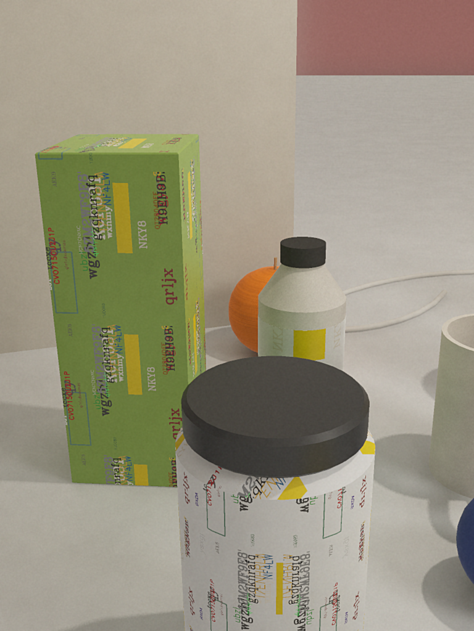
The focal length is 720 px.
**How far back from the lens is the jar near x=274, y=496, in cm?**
23.4 cm

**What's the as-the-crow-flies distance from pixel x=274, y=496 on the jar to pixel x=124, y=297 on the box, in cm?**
18.3 cm

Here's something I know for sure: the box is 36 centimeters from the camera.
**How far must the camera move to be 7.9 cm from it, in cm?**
28.1 cm

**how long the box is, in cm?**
19.1 cm

